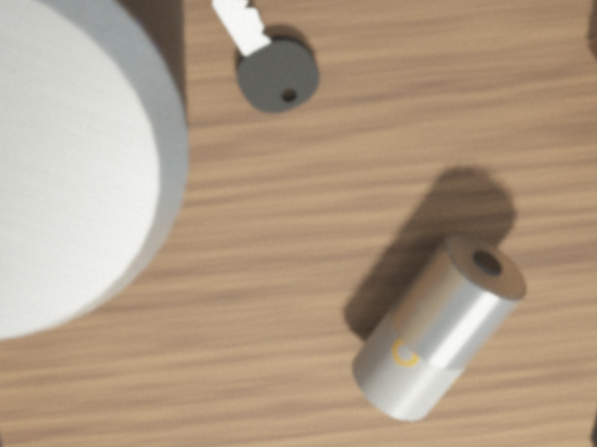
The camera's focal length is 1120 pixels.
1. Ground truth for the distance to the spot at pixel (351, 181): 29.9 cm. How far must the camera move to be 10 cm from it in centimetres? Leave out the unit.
19.9
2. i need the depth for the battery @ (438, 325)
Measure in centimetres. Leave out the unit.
30.2
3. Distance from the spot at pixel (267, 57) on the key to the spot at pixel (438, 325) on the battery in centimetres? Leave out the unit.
8.7
